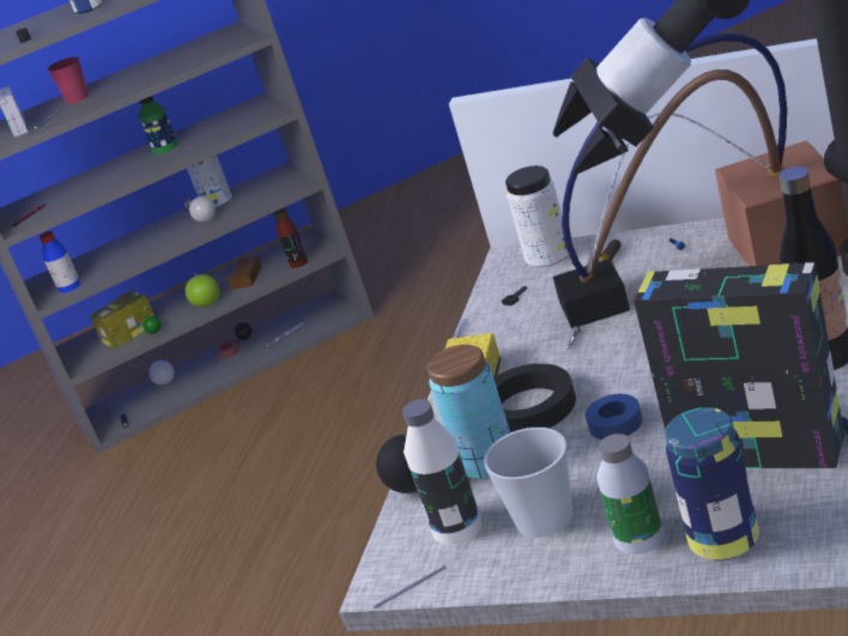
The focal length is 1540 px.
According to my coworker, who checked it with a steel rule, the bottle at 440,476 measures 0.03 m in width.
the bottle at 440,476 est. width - 0.03 m.
